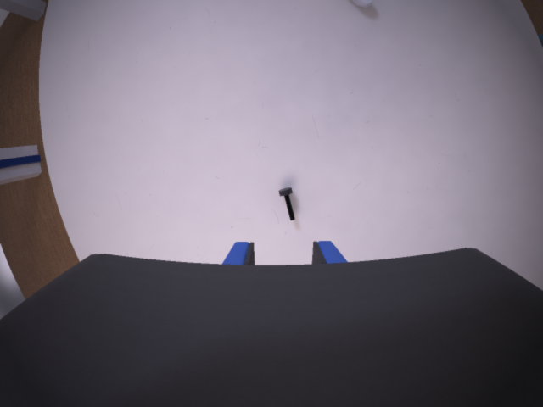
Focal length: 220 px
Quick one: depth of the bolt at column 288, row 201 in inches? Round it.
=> 6
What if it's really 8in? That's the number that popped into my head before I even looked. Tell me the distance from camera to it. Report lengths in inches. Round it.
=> 6
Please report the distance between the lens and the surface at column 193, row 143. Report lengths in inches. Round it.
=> 6
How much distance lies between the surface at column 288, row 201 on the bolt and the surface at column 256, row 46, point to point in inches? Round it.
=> 5
